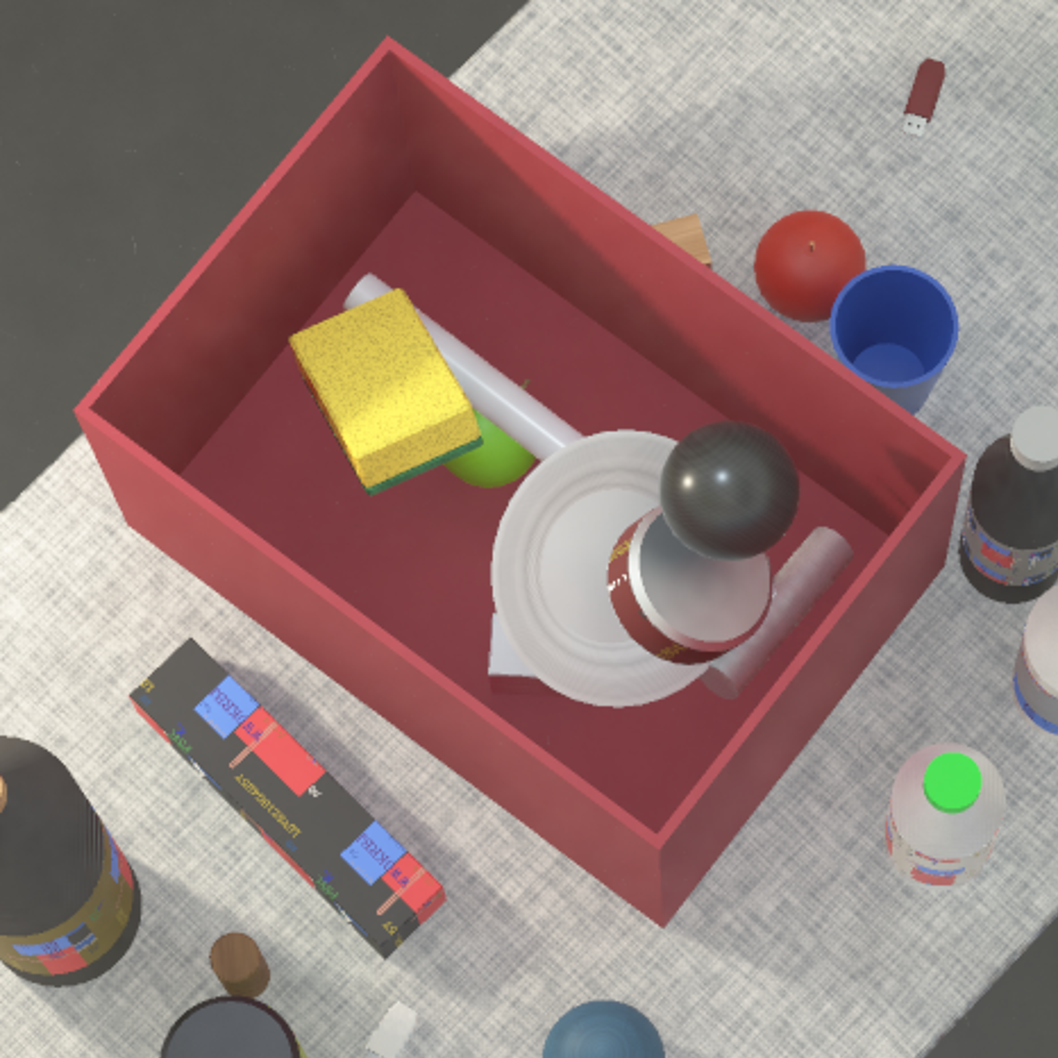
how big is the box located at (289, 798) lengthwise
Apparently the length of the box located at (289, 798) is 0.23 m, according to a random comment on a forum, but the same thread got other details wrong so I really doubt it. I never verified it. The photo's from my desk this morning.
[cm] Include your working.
Depth ≈ 239.9 cm
Edges: (158, 668), (417, 927)
Size in the image = √((417 − 158)² + (927 − 668)²) = 366 px
Focal length ≈ 4400 px
Real size = depth × size in the image / focal length = 239.9 × 366 / 4400 = 20.0 cm
